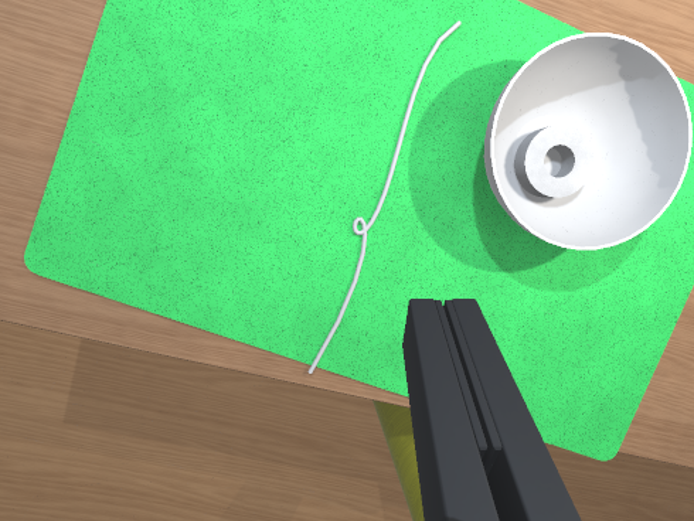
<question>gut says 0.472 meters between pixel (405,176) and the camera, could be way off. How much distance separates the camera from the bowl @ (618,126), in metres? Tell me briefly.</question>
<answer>Estimated at 0.376 meters.</answer>
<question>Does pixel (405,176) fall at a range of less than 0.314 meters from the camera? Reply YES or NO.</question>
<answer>NO</answer>
